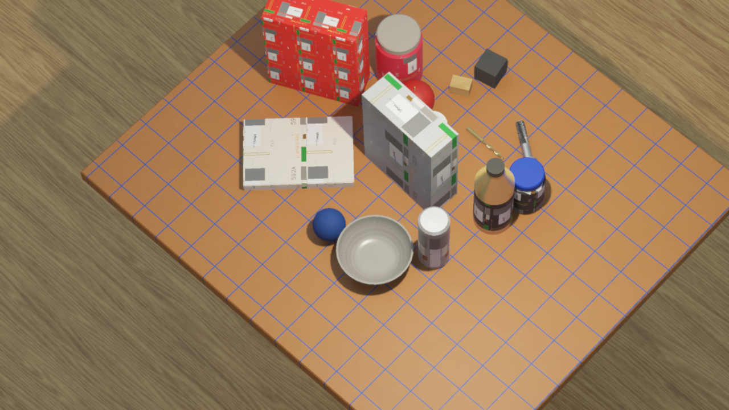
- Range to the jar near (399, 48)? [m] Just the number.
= 3.82
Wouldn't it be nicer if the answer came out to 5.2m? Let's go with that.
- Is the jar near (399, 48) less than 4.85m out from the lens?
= yes
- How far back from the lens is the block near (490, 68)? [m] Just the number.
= 3.91
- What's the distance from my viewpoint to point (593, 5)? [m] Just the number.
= 4.89
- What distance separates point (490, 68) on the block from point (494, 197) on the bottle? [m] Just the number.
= 0.31
